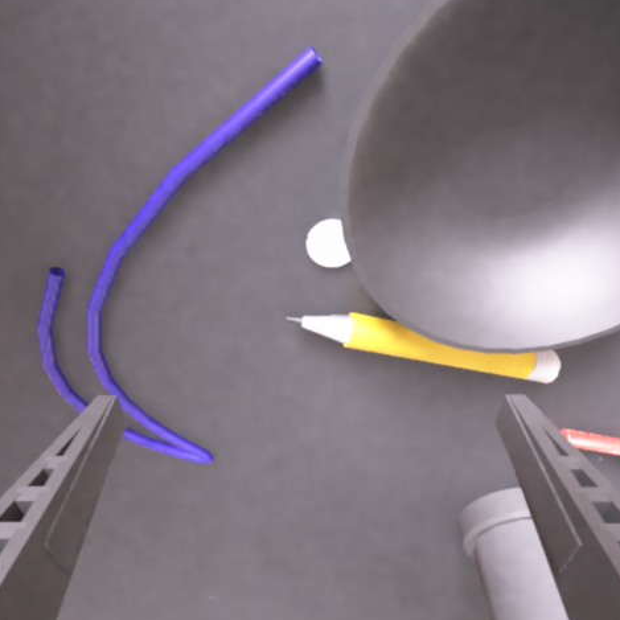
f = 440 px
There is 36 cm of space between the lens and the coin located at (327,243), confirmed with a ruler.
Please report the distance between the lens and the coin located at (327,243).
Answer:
36 cm.
